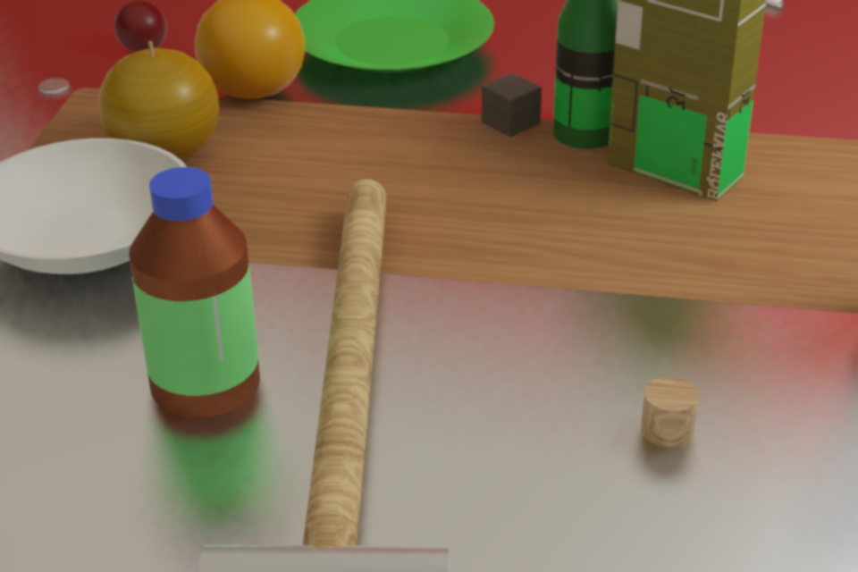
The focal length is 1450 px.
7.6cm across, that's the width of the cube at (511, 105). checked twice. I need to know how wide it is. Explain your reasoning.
Real size ≈ 7.6 cm (from the question)
There's nothing to calculate: the width is 7.6 cm.
